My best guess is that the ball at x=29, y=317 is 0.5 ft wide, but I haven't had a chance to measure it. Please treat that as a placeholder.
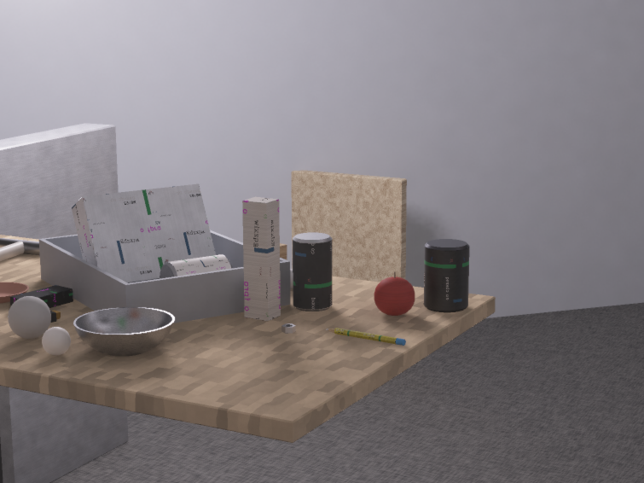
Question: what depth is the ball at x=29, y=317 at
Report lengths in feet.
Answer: About 6.9 ft from the camera.

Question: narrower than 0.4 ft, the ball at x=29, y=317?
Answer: yes

